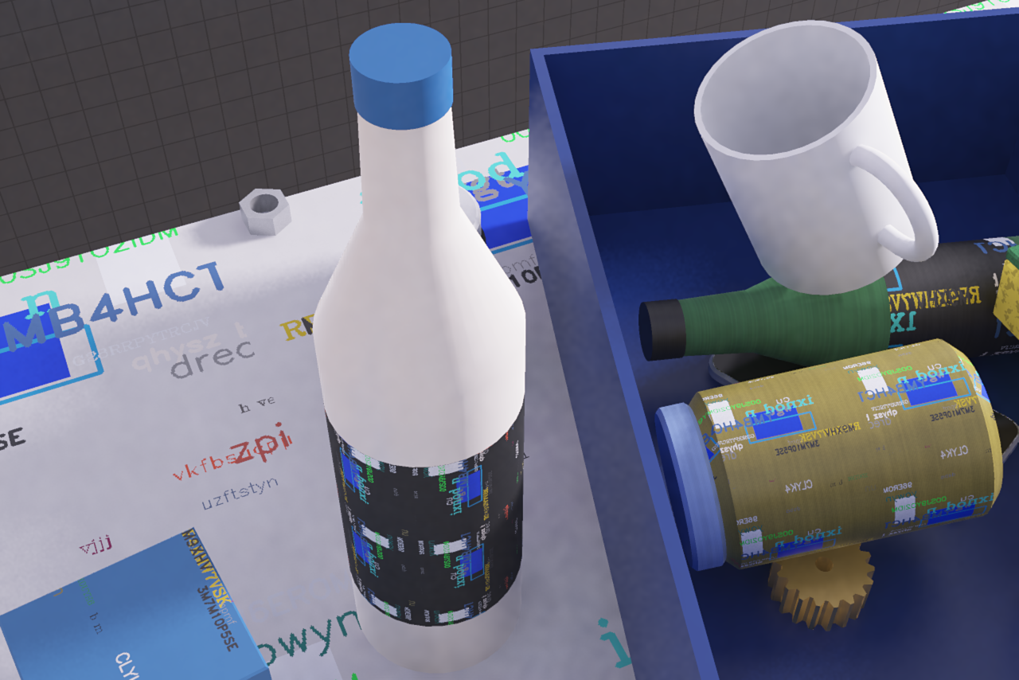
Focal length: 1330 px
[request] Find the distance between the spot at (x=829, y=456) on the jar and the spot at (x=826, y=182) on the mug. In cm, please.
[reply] It comes to 12.2 cm.
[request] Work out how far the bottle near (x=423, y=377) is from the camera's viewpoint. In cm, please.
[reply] Depth: 44.6 cm.
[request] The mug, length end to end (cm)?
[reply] I'd say 13 cm.
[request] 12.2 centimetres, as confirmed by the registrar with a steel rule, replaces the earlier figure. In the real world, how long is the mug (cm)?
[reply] 12.2 cm end to end.
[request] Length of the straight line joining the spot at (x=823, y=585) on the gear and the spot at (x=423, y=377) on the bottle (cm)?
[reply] I get 22.7 cm.
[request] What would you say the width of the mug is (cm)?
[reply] 7.4 cm wide.
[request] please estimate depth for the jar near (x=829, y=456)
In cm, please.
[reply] That's 51.3 cm.
